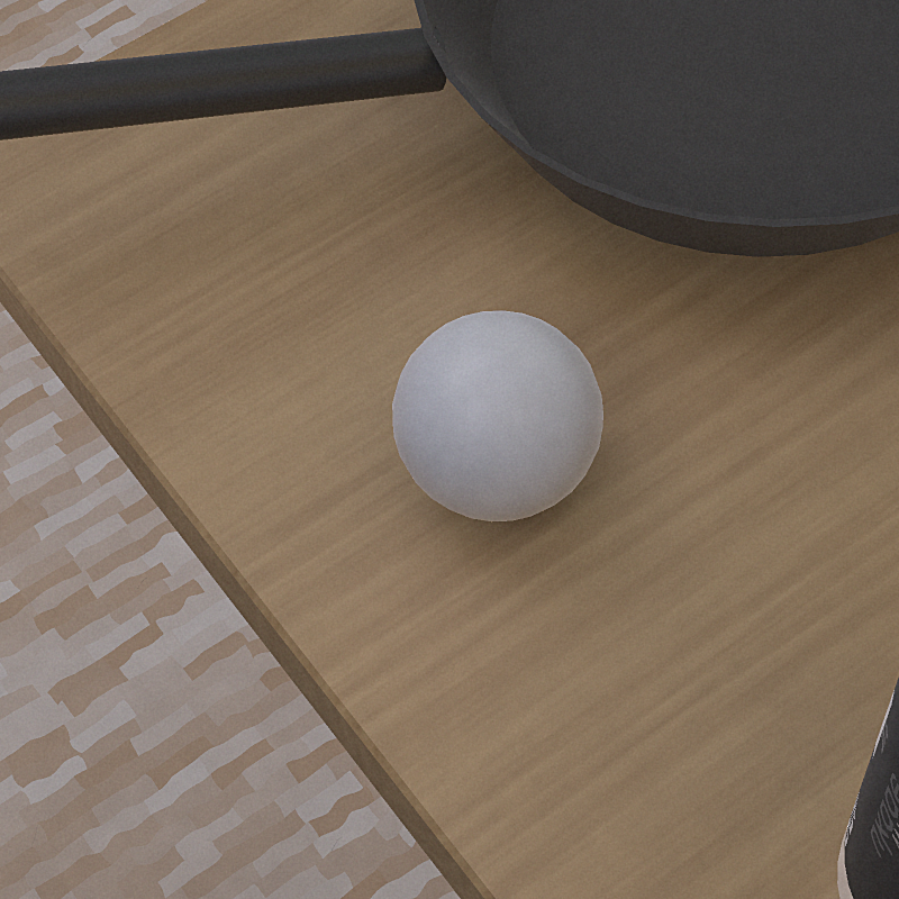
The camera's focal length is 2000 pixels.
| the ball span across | 6.1 cm. |
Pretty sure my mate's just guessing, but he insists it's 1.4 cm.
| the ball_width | 6.1 cm. |
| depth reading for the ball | 56.4 cm. |
